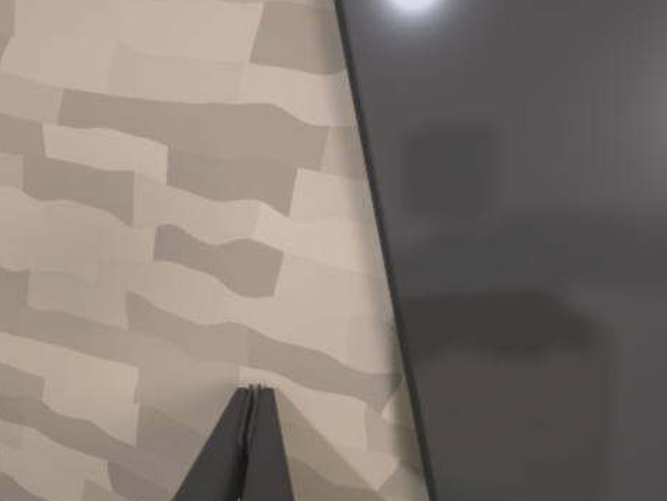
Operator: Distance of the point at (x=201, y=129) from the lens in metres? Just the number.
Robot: 0.096
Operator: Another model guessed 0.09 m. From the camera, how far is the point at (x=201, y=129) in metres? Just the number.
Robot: 0.096
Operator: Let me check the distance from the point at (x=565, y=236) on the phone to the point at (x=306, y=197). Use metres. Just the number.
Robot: 0.047
